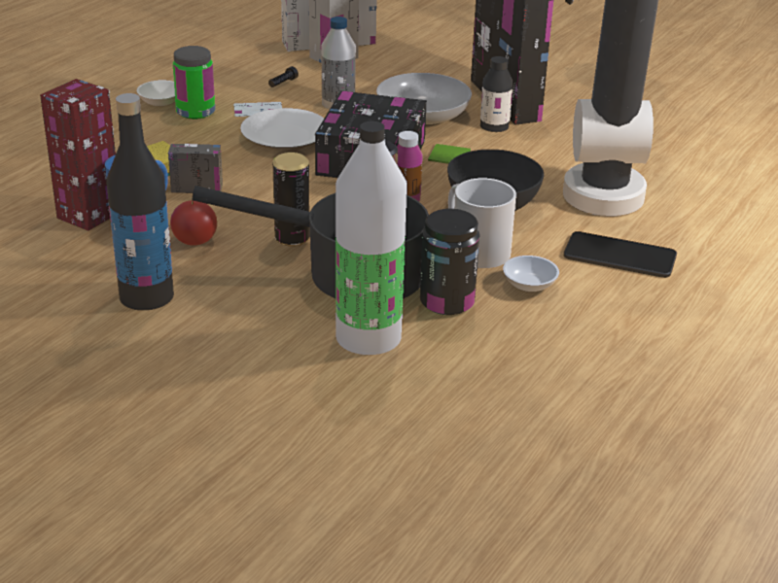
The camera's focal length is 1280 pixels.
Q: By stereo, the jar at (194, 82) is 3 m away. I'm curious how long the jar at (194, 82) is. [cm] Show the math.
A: Depth ≈ 300.0 cm (given)
Endpoints: (191, 45), (196, 119)
Span in pixels = sqrt((196 - 191)^2 + (119 - 45)^2) = 74 px
Actual span = depth * span in pixels / focal length = 300.0 * 74 / 1280 = 17.3 cm
